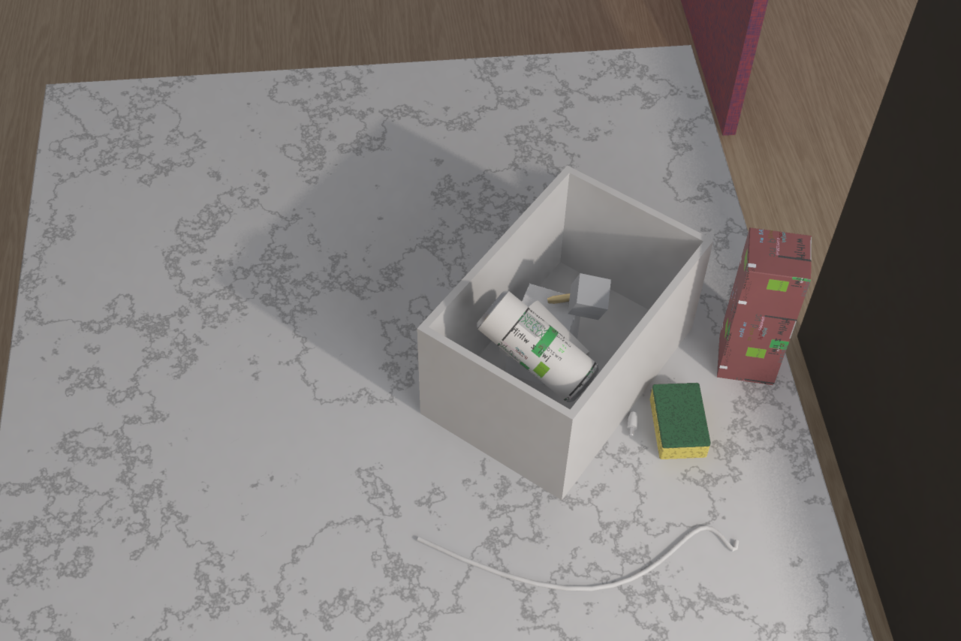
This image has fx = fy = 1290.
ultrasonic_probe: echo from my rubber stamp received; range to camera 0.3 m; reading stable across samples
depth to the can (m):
1.4
